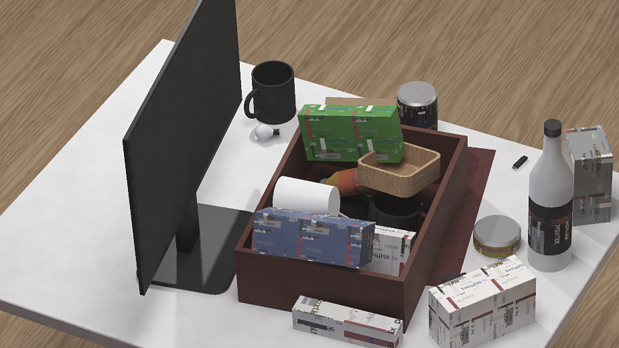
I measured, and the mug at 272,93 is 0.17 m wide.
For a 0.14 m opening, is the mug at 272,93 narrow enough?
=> no
